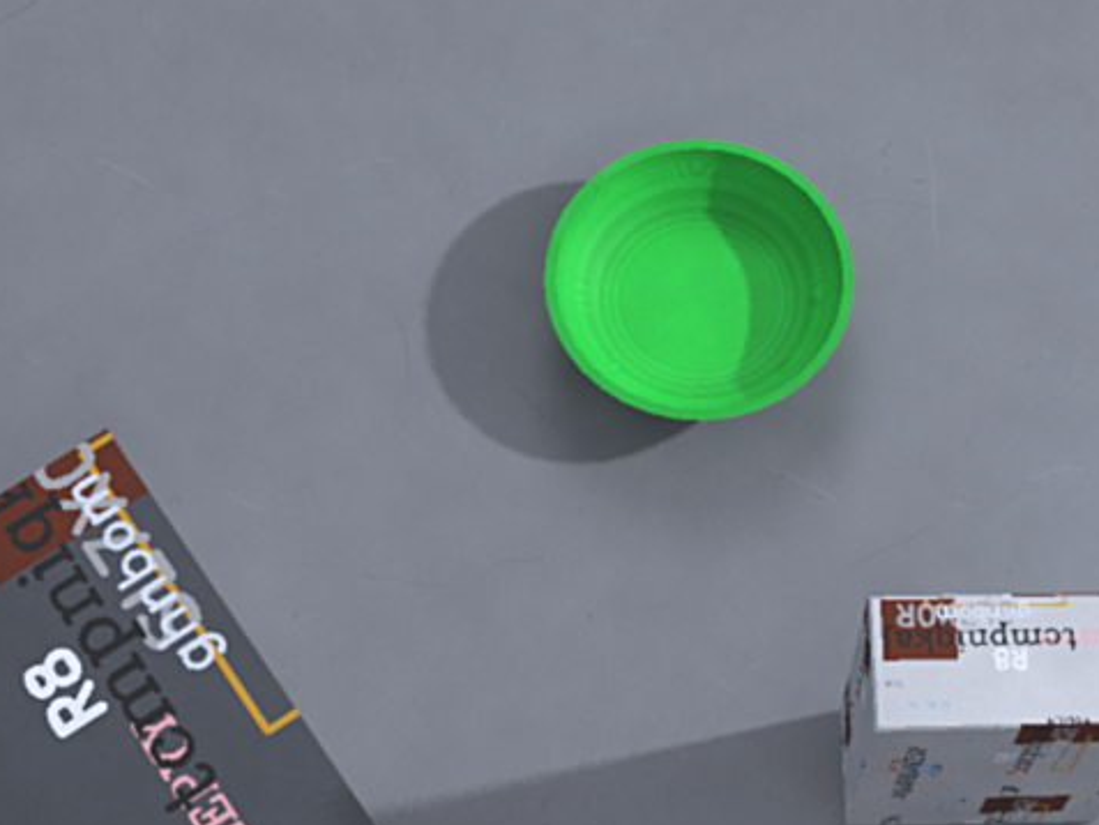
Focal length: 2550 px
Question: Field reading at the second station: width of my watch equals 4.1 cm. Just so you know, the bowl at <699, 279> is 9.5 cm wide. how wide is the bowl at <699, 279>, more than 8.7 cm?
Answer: Yes.

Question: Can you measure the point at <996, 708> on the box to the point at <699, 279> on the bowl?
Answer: 21.4 cm.

